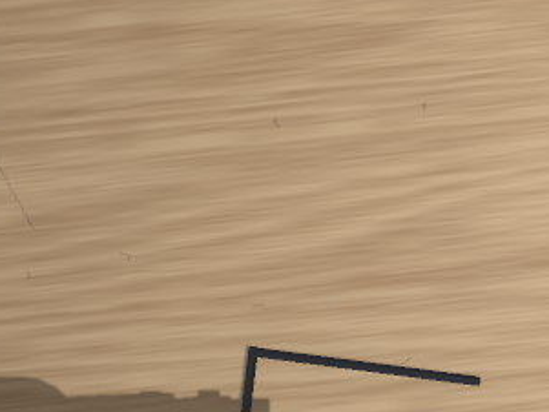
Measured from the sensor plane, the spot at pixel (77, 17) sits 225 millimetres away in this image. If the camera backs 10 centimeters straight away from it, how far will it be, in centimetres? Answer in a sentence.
That would be 32.5 centimeters.

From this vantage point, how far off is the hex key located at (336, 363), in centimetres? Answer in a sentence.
The camera is 21.1 centimeters from the hex key located at (336, 363).

